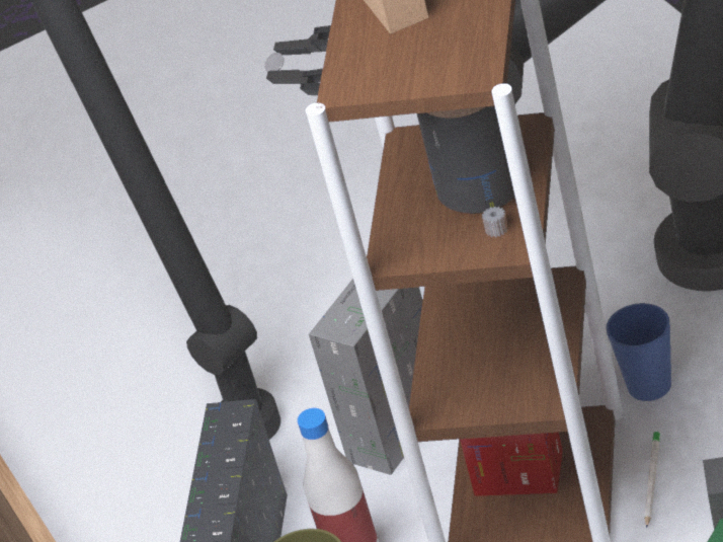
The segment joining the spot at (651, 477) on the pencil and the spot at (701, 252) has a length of 1.1 feet.
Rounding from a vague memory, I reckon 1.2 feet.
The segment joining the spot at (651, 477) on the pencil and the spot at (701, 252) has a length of 1.1 feet.
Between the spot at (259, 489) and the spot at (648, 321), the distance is 1.6 feet.
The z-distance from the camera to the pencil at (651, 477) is 9.5 feet.
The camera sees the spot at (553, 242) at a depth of 10.6 feet.
